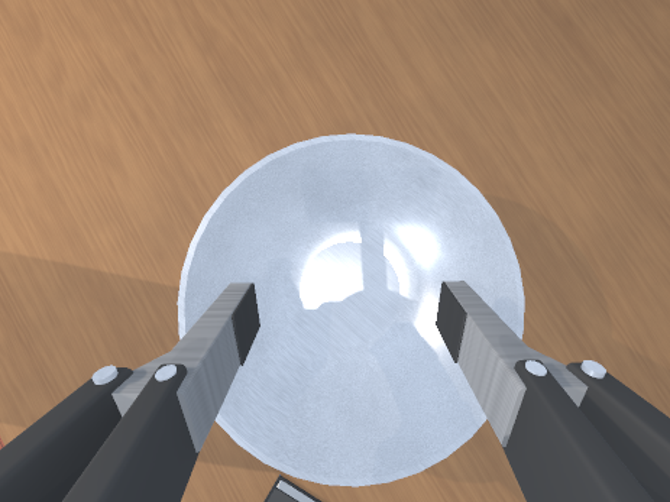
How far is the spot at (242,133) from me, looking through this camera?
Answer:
0.188 meters.
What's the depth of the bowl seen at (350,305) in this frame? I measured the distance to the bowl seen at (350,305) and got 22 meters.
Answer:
That 22 meters doesn't fit this picture. I'd estimate 0.174 meters.
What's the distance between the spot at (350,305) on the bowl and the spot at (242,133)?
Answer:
0.14 meters.
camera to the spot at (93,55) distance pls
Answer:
0.196 meters.
